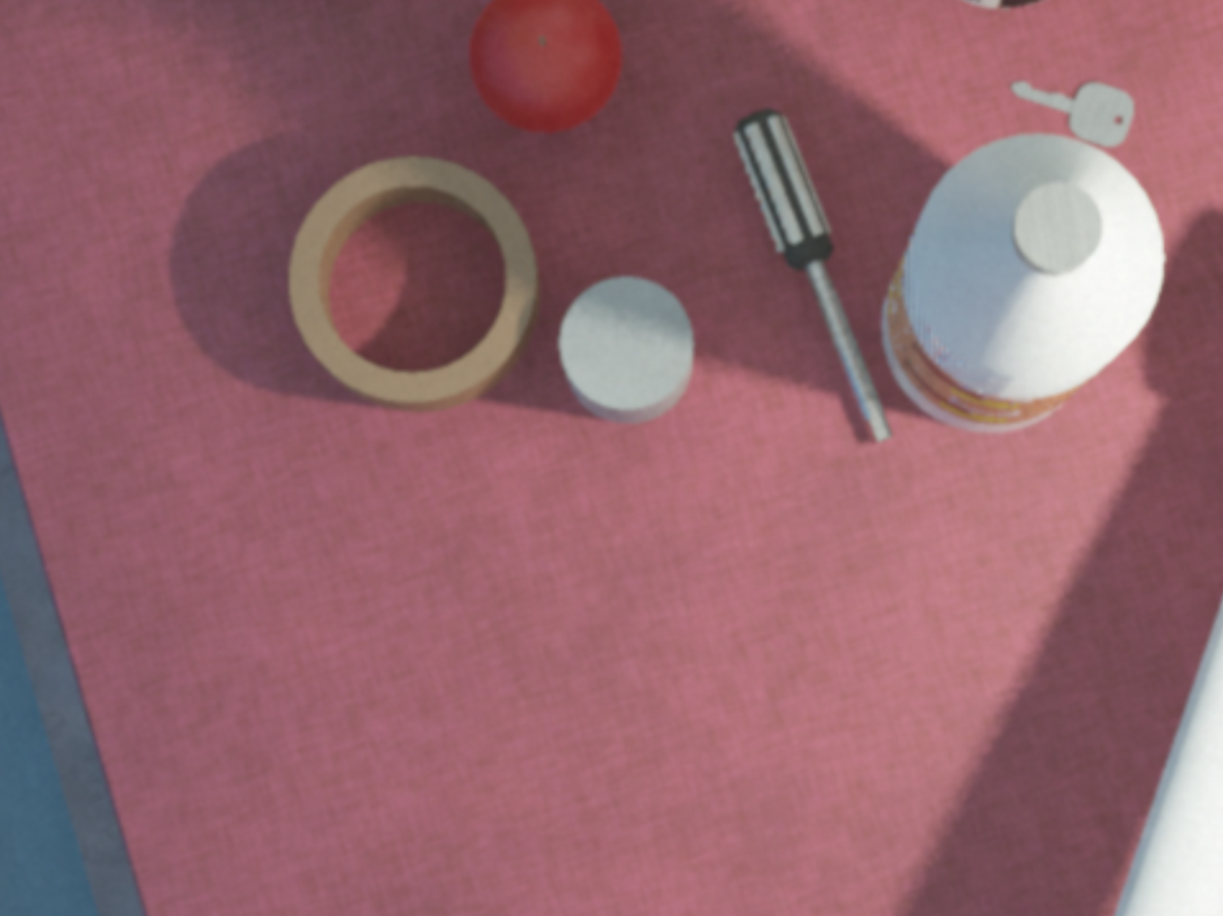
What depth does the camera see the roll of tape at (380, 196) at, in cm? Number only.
161
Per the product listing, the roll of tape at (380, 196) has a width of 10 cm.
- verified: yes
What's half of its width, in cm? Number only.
5
